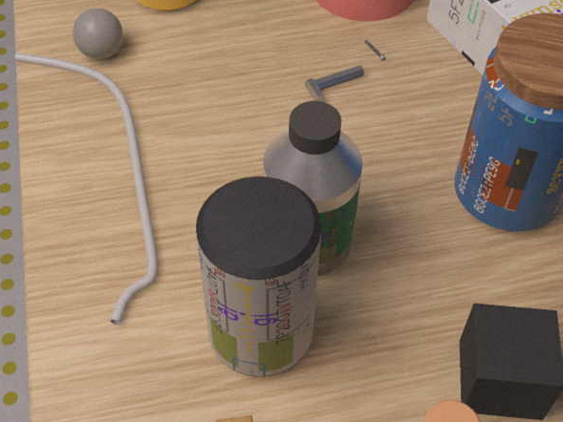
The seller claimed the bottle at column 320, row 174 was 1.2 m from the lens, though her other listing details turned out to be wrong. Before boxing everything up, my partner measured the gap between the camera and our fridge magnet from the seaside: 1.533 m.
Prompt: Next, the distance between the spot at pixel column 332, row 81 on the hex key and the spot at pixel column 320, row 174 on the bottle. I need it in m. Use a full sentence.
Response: As the crow flies, the spot at pixel column 332, row 81 on the hex key to the spot at pixel column 320, row 174 on the bottle is 0.188 m.

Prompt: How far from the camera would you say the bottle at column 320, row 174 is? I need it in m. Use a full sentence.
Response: The z-distance from the camera to the bottle at column 320, row 174 is 0.498 m.

